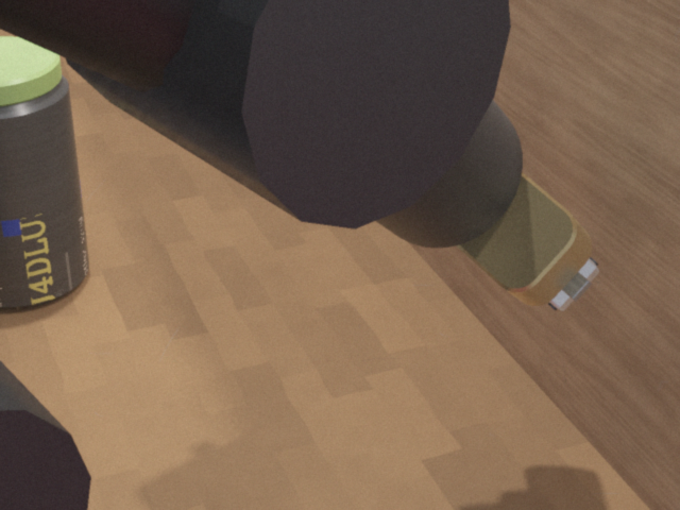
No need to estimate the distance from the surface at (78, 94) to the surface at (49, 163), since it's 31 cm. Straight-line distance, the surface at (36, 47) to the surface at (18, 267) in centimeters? Approximately 11.7 cm.
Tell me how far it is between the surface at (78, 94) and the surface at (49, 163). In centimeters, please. 31 cm.
